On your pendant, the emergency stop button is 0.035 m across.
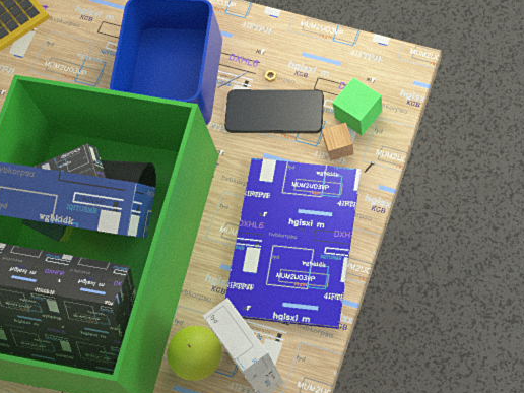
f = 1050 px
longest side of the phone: 0.15 m.
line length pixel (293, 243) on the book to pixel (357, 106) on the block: 0.22 m.
